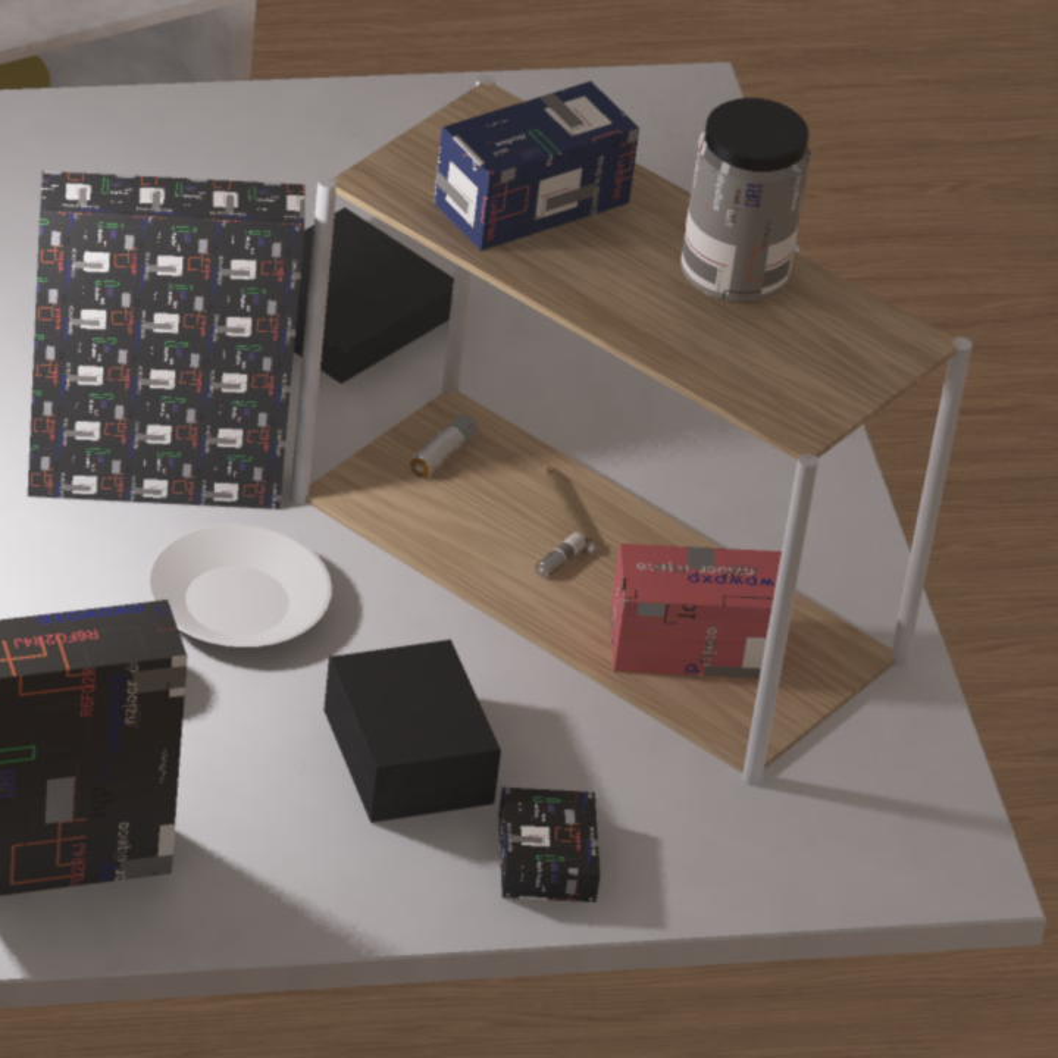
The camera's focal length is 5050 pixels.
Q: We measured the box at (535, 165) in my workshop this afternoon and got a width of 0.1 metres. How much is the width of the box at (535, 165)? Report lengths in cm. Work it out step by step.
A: True span = 10.0 cm (from the question)
So the width is 10.0 cm.
